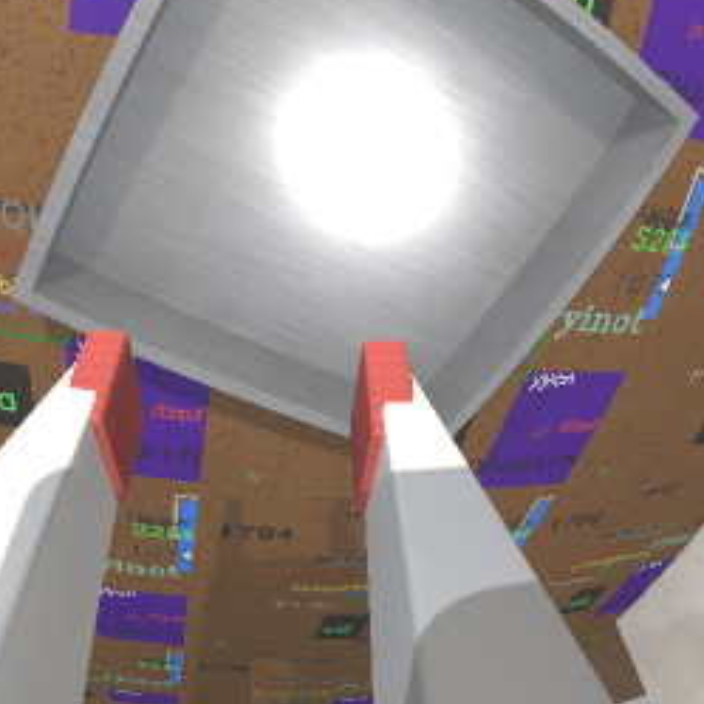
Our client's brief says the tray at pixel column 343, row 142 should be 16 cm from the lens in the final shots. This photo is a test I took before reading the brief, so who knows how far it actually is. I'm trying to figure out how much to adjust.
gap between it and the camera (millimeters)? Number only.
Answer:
204
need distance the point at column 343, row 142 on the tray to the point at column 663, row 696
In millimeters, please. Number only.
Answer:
769
